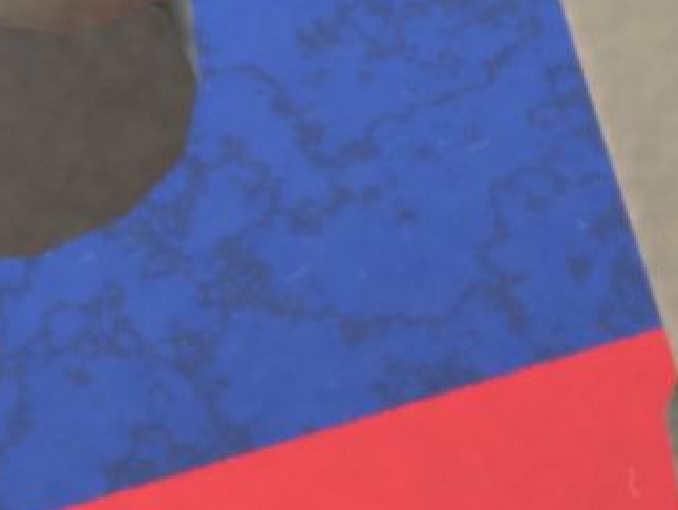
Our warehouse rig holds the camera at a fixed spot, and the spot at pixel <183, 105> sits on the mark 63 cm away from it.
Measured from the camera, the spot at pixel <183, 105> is 63 cm away.
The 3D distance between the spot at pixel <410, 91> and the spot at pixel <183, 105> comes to 147 cm.
